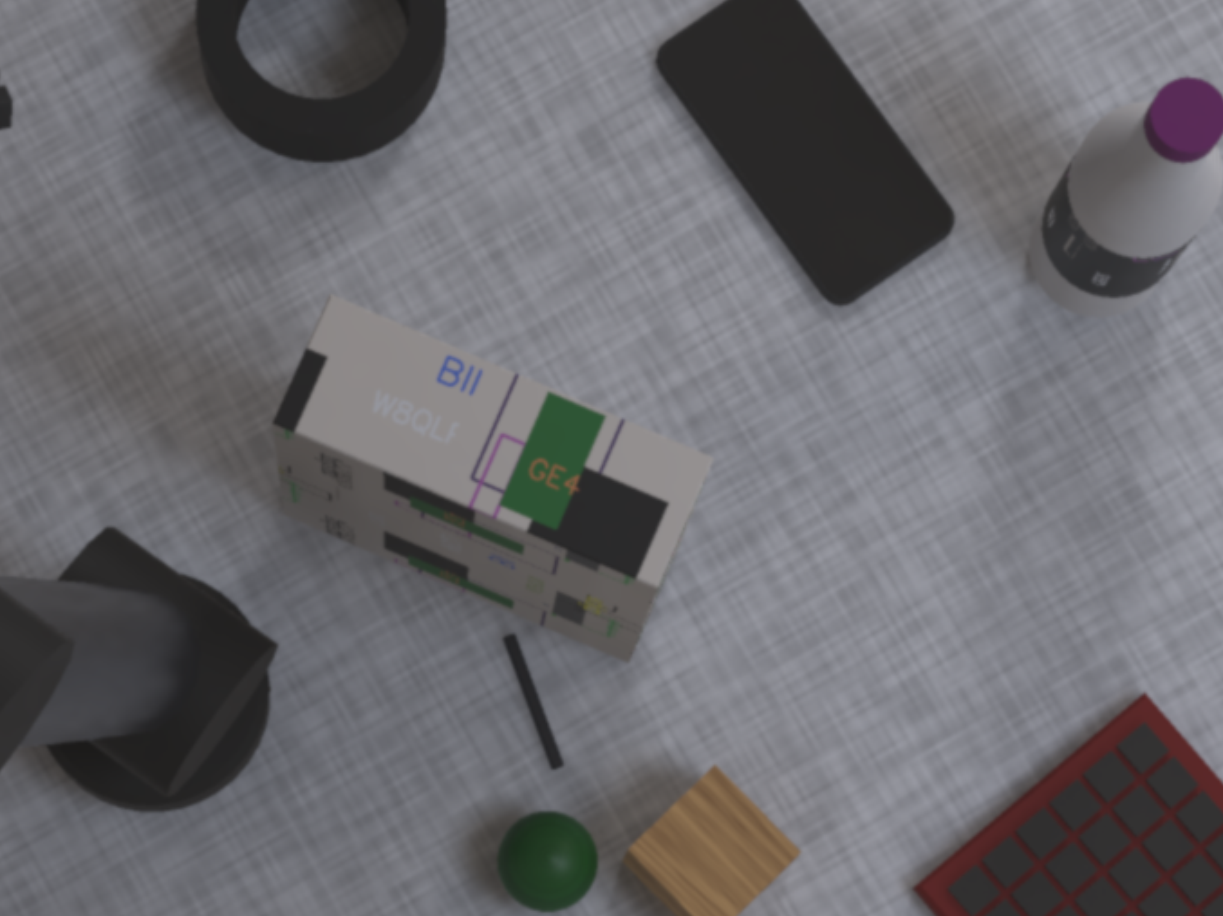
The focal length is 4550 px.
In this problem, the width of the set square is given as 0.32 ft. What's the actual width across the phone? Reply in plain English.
I'd put it at 0.2 ft.
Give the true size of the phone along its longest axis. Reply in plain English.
Around 0.5 ft long.
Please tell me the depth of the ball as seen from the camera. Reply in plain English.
It's about 6.2 ft away.
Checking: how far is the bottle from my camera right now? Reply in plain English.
About 6 ft from the camera.
